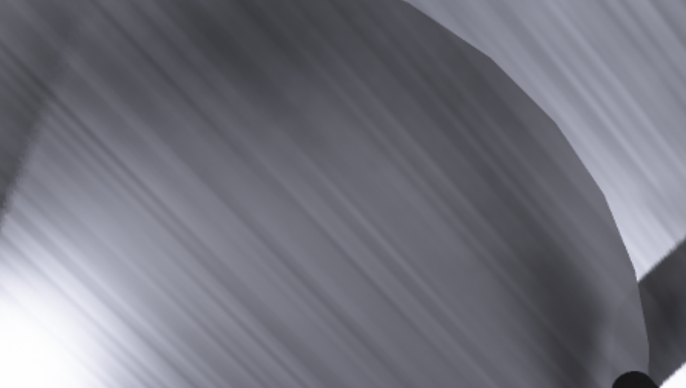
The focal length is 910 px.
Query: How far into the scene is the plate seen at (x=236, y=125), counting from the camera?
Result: 0.086 m
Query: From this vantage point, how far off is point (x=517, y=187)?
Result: 0.092 m
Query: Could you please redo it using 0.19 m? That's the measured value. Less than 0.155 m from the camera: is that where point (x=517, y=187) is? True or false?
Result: False
